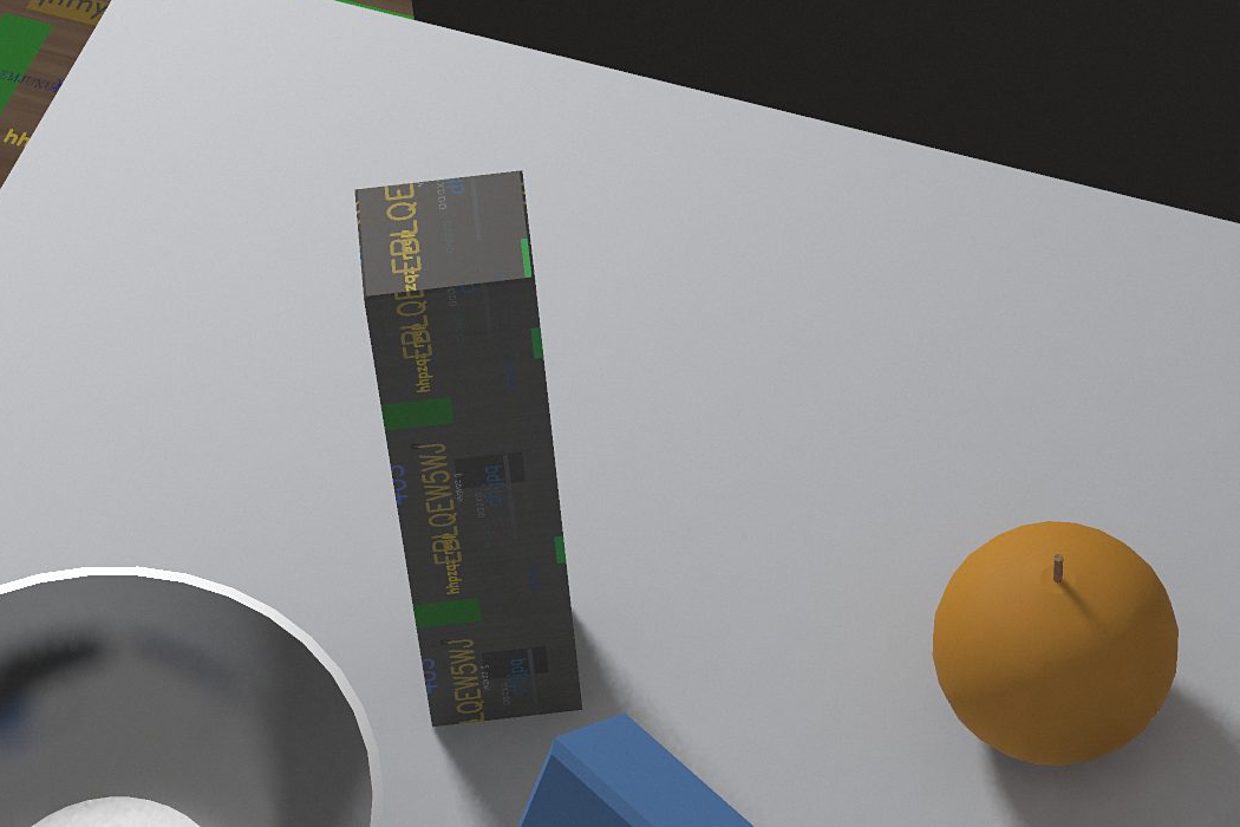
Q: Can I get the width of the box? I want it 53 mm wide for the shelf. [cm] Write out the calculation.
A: Depth ≈ 116.5 cm
Opposite edges: (390, 458), (552, 440)
Size in pixels = sqrt((552 - 390)^2 + (458 - 440)^2) = 163 px
Focal length ≈ 4400 px
Actual size = depth * size in pixels / focal length = 116.5 * 163 / 4400 = 4.3 cm
